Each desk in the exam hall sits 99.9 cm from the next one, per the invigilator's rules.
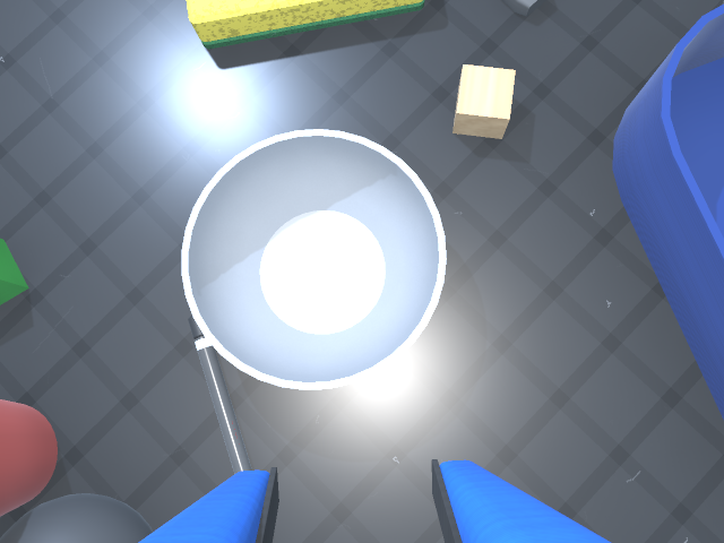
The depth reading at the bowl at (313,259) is 31.9 cm.
